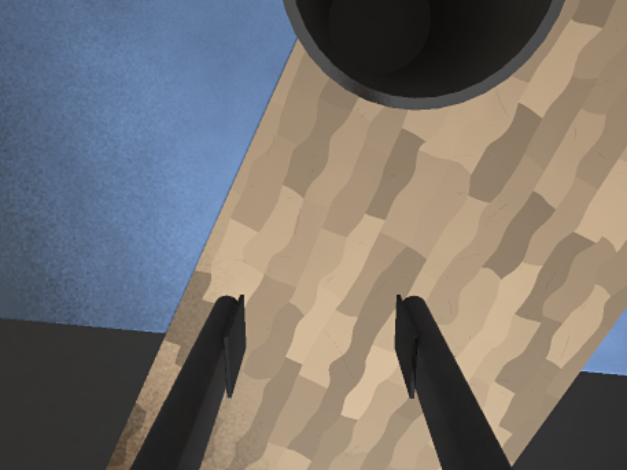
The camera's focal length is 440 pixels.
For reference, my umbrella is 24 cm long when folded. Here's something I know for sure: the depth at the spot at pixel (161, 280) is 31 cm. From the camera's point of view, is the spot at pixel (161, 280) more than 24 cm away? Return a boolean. true
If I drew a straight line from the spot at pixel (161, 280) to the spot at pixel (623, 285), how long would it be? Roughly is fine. about 32 cm
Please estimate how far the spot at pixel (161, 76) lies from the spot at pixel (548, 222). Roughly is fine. about 27 cm
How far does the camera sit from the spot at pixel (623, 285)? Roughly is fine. about 30 cm
